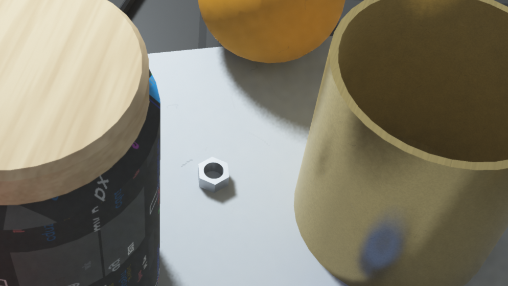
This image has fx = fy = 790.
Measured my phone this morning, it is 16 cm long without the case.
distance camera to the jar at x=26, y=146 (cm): 20.2
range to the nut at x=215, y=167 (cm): 34.7
